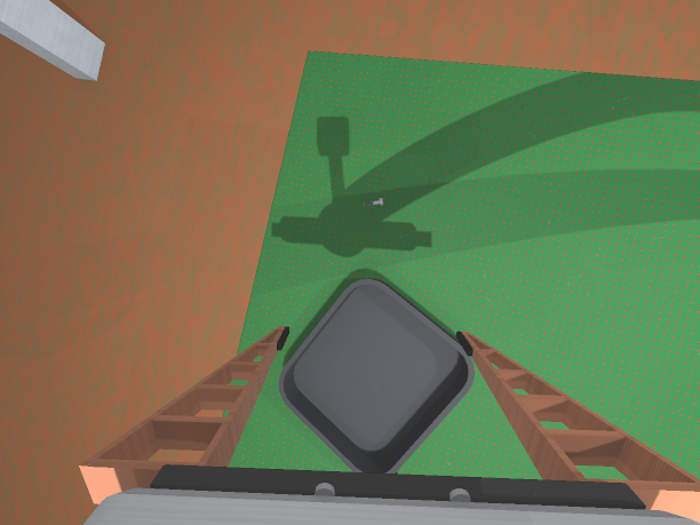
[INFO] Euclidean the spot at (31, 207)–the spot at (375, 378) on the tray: 79 inches.
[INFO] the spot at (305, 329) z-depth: 15 inches.
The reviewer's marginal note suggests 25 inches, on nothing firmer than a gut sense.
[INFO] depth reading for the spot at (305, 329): 15 inches.
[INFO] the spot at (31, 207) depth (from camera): 53 inches.
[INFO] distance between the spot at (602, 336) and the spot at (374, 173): 13 inches.
